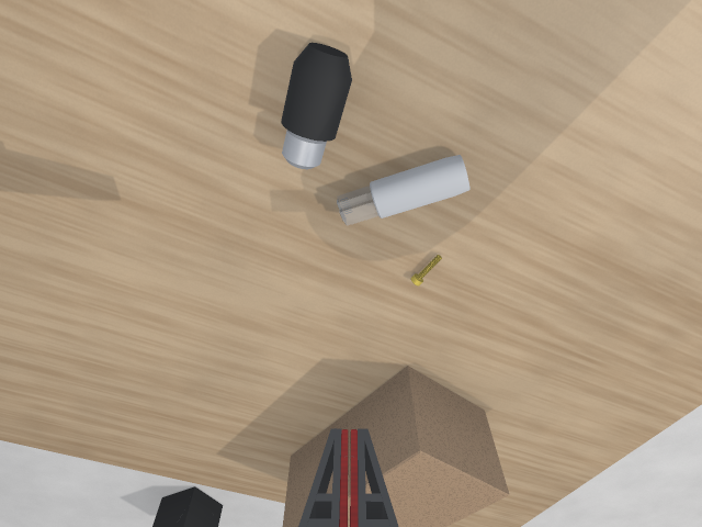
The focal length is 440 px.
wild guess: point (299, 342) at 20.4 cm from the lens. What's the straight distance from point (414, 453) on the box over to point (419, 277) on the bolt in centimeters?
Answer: 8.5 cm or so.
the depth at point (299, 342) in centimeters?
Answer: Somewhere near 24.5 cm.
